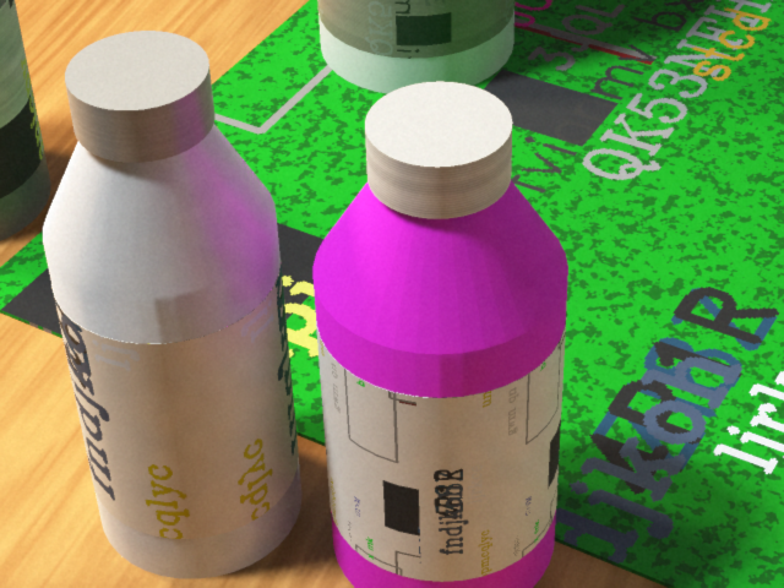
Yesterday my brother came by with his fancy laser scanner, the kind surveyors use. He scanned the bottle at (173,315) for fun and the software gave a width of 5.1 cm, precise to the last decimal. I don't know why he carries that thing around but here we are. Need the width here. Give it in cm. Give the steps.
Actual span = 5.1 cm (from the question)
No estimate is needed, so the answer is 5.1 cm.
